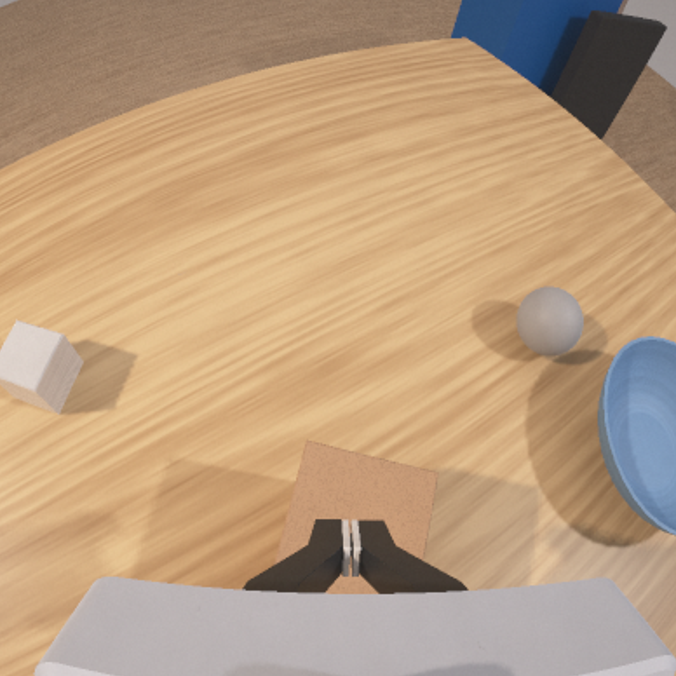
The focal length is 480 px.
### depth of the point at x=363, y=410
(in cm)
32.4 centimetres

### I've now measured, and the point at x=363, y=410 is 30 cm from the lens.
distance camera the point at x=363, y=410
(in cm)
30 centimetres

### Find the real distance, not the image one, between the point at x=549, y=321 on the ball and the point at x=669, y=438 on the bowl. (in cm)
15.2 centimetres

